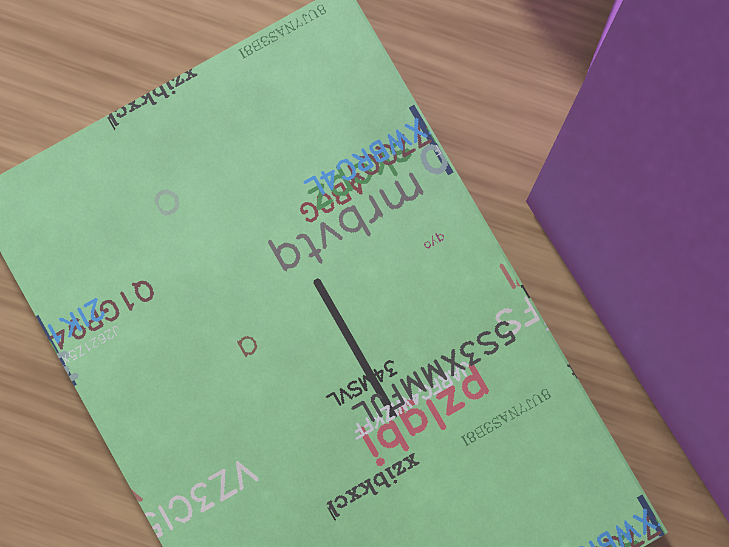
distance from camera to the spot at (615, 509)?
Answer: 604 millimeters
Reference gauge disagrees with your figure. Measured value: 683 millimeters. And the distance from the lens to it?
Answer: 683 millimeters
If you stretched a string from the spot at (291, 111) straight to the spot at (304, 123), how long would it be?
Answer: 6 millimeters
